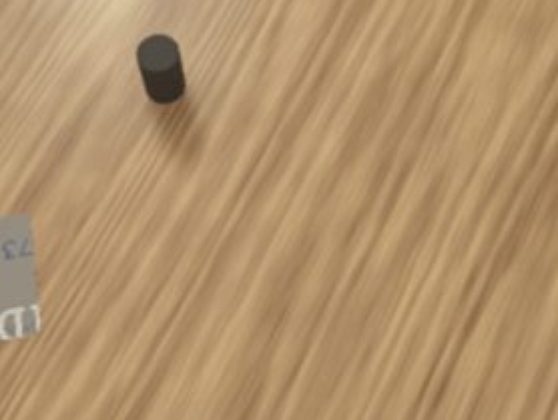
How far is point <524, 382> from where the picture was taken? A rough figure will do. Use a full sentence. Point <524, 382> is at a depth of 32 cm.
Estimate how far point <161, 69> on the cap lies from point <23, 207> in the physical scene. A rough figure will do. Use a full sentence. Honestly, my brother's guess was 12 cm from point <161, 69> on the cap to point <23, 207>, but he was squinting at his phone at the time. Between point <161, 69> on the cap and point <23, 207>, the distance is 8 cm.
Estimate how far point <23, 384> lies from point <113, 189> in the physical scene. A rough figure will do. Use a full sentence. The direct distance between point <113, 189> and point <23, 384> works out to 9 cm.
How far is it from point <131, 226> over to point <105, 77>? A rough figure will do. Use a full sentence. Between point <131, 226> and point <105, 77>, the distance is 7 cm.
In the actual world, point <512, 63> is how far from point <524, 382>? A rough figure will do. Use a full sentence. The segment joining point <512, 63> and point <524, 382> has a length of 14 cm.
